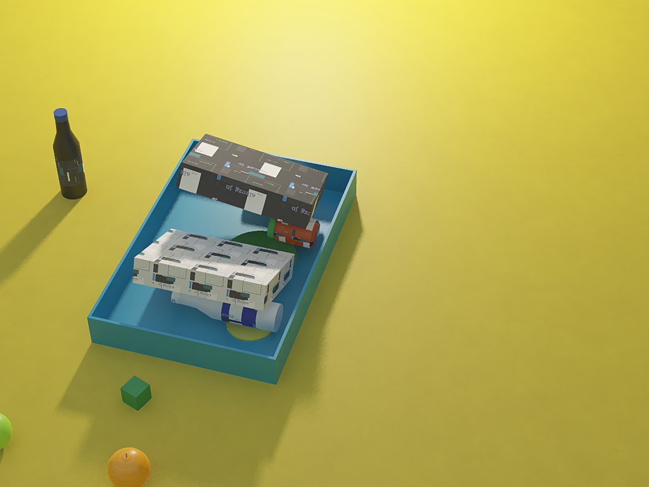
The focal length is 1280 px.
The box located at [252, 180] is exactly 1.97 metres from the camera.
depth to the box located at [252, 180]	1.97 metres.
